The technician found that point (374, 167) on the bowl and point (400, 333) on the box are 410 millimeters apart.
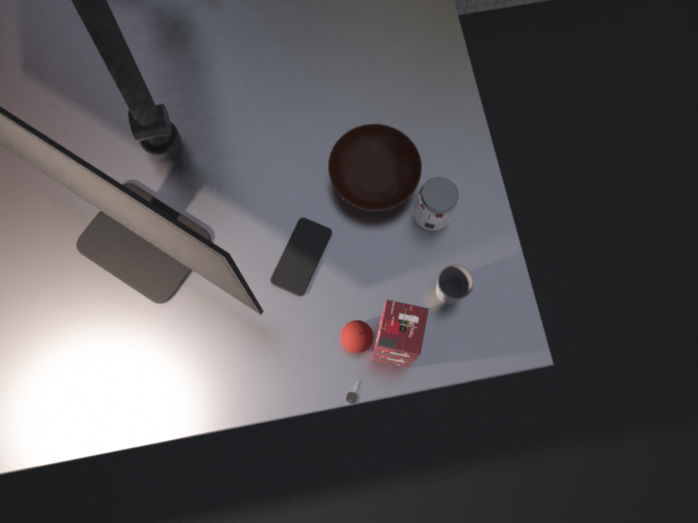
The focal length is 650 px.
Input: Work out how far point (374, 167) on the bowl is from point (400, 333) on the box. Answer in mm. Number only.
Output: 410
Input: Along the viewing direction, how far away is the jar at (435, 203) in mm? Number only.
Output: 1175
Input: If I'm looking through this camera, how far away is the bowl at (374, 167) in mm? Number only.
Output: 1305
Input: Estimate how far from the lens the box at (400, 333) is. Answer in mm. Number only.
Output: 1030
